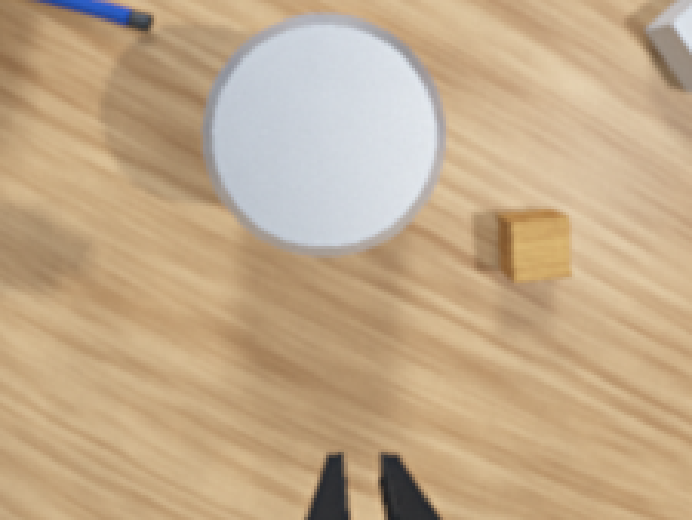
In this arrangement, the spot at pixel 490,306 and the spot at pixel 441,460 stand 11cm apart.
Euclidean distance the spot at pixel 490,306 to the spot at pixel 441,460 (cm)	11
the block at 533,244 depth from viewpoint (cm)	40
